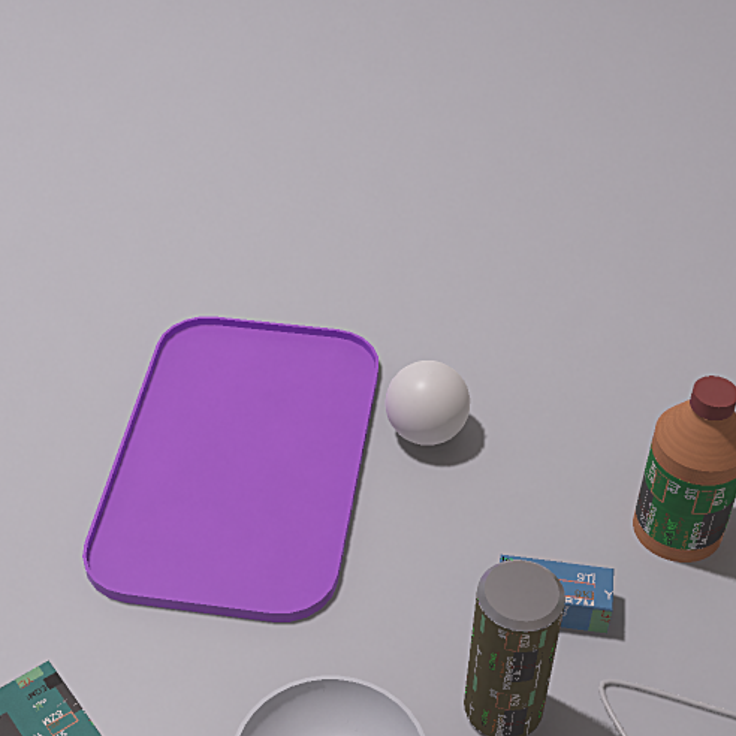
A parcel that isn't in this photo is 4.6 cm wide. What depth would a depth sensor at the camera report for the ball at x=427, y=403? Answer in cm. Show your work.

True size ≈ 6.3 cm
Edges: (386, 403), (468, 403)
Apparent size = 468 − 386 = 82 px
Focal length ≈ 1350 px
Depth = focal length × true size / apparent size = 1350 × 6.3 / 82 = 103.7 cm
